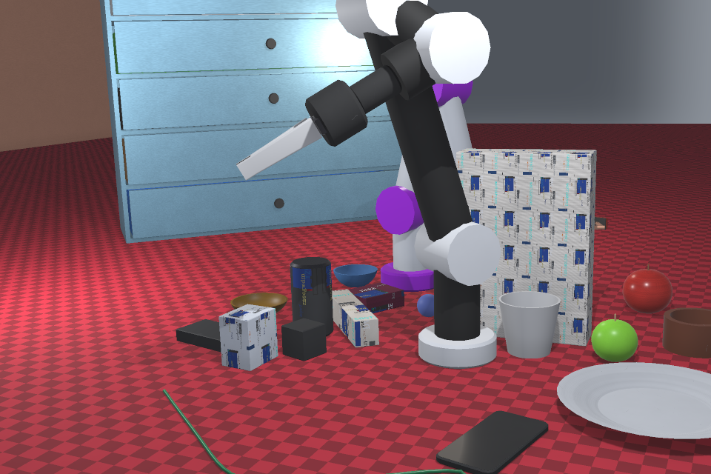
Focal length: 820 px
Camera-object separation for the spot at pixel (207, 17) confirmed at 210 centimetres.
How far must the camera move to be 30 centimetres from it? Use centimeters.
180 centimetres
